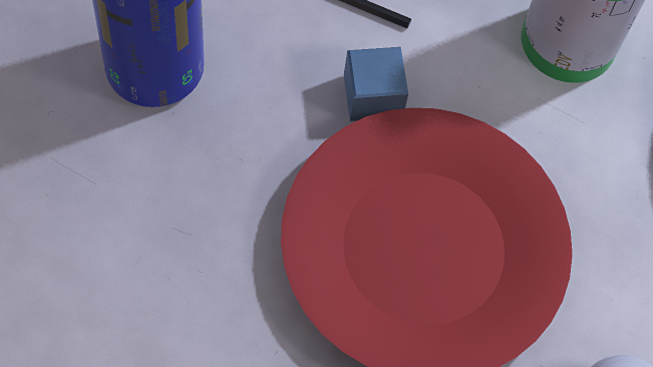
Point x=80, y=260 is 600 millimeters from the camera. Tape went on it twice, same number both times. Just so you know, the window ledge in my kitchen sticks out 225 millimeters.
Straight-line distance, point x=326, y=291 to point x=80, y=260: 113 millimeters.
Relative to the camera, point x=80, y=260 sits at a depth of 600 millimeters.
